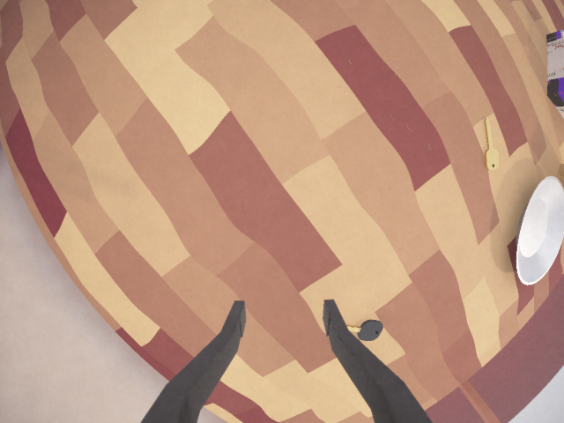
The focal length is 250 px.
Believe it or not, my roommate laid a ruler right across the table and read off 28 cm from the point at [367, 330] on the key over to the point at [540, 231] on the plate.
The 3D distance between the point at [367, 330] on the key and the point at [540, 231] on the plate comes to 28 cm.
